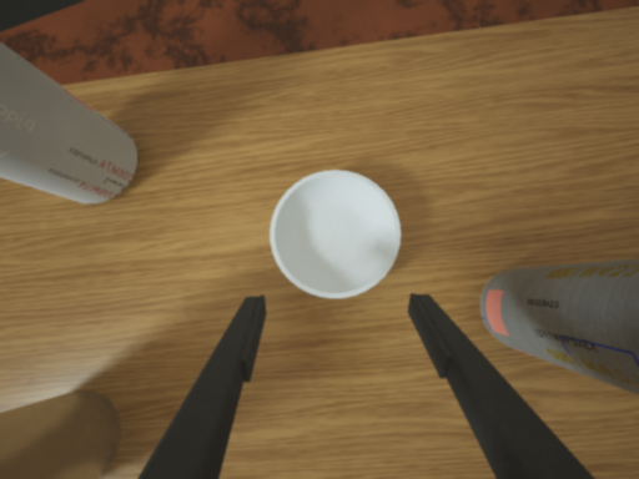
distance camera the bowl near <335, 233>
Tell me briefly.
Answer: Depth: 191 millimetres.
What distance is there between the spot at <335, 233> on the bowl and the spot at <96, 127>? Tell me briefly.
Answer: Roughly 172 millimetres.
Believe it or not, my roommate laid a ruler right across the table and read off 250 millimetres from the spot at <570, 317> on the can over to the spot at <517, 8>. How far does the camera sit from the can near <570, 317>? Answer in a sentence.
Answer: That's 108 millimetres.
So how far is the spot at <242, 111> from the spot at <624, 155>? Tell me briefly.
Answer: Straight line: 285 millimetres.
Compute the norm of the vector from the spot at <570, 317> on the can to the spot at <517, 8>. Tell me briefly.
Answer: Based on your figure, 250 millimetres.
